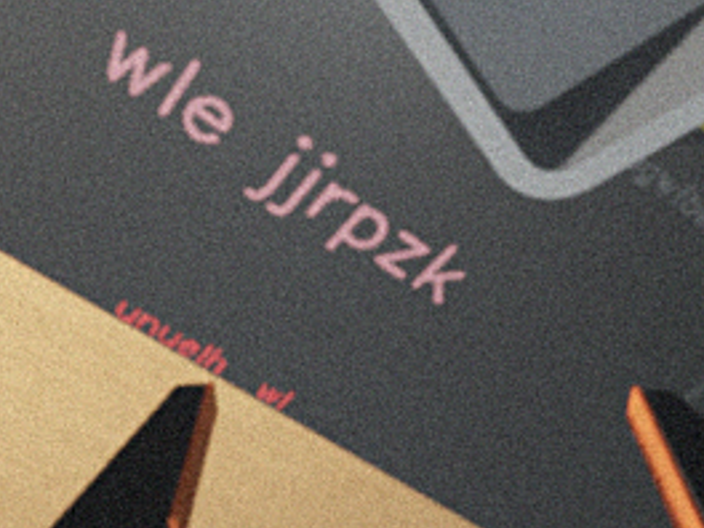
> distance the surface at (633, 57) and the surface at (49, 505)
Straight line: 177.4 cm.
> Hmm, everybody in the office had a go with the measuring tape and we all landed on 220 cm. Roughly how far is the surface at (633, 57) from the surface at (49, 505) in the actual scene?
No need to estimate: it's 220 cm.
